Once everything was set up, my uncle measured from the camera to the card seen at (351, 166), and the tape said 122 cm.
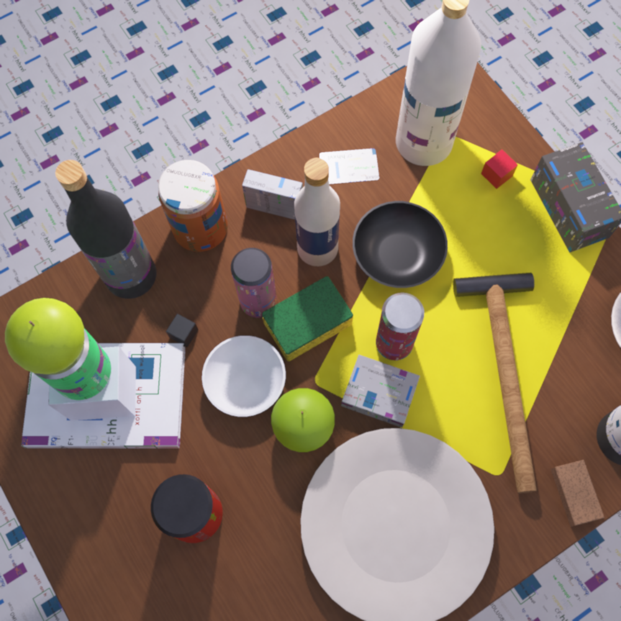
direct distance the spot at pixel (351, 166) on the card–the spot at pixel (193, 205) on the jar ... 29 cm
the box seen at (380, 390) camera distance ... 107 cm
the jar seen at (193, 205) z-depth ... 105 cm
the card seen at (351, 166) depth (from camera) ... 122 cm
